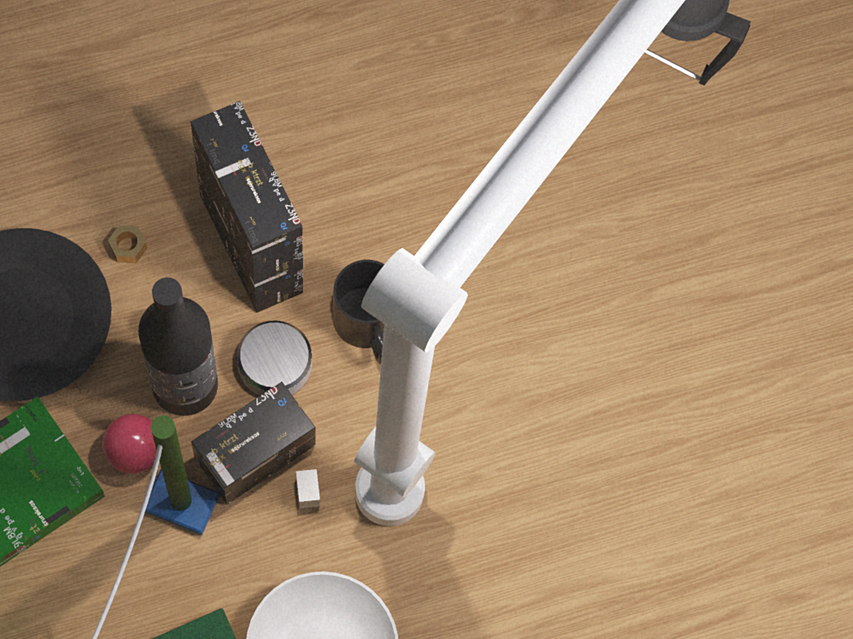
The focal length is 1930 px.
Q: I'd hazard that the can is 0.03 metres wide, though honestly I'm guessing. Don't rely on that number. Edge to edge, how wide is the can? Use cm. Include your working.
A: Distance ≈ 217.5 cm
Edge pixels: (237, 358), (311, 358)
Size in the image = 311 - 237 = 74 px
True size = distance × size in the image / focal length = 217.5 × 74 / 1930 = 8.3 cm
